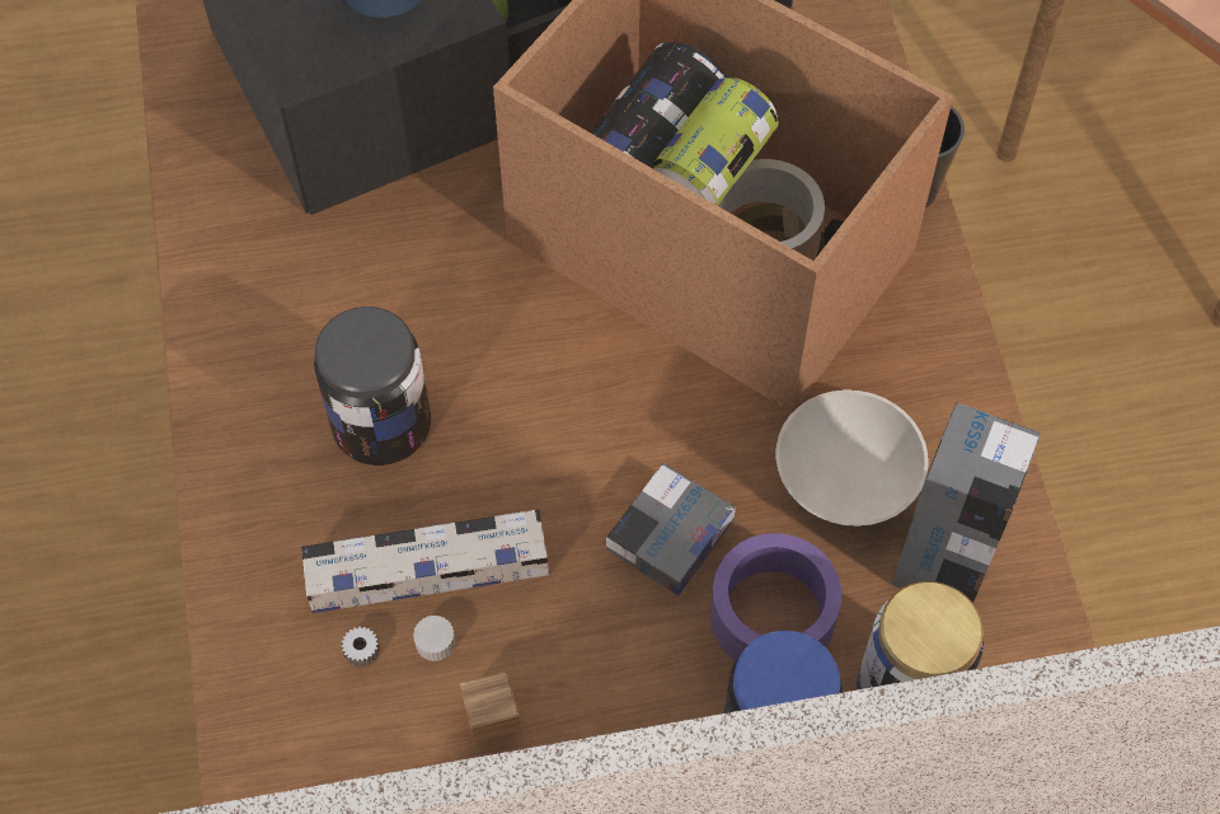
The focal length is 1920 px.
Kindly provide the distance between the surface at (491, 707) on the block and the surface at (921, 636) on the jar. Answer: I get 1.1 ft.
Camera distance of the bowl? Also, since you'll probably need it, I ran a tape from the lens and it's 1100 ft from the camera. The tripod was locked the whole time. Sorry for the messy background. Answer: That 1100 ft doesn't fit this picture. I'd estimate 5.2 ft.
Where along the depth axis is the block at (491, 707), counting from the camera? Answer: Looks like 4.8 ft.
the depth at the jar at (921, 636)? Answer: It's roughly 4.5 ft from the lens.
